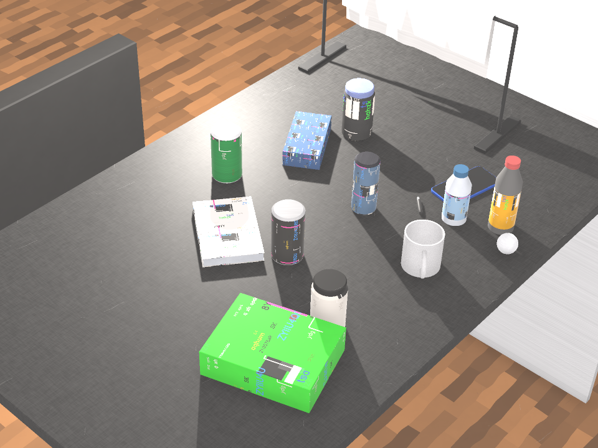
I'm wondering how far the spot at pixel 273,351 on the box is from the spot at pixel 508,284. approximately 1.7 ft
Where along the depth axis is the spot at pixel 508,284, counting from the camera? approximately 7.1 ft
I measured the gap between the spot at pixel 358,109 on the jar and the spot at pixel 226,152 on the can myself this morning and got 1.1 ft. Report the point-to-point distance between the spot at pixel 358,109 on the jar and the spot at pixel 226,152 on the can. 1.1 ft
